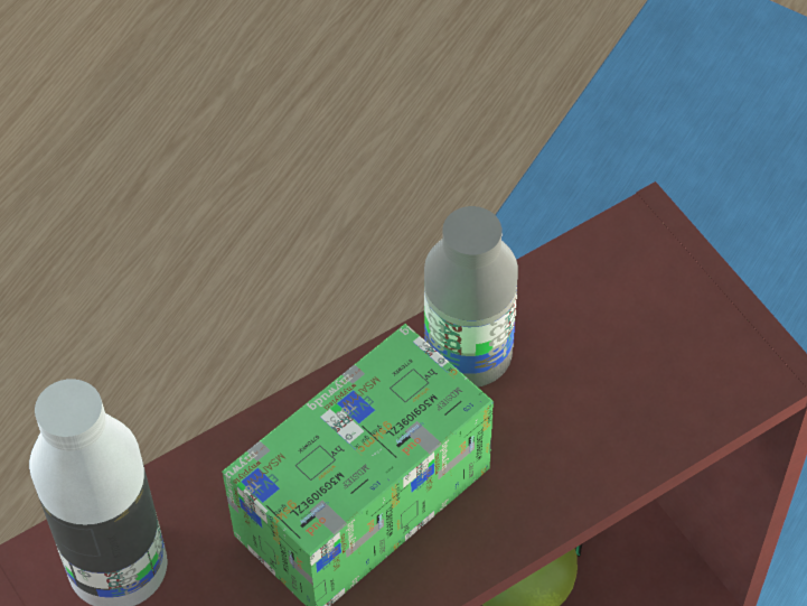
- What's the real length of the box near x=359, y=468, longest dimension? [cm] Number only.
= 14.1
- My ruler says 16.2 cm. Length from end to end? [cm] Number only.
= 16.2
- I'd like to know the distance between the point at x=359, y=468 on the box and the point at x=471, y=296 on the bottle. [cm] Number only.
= 12.5
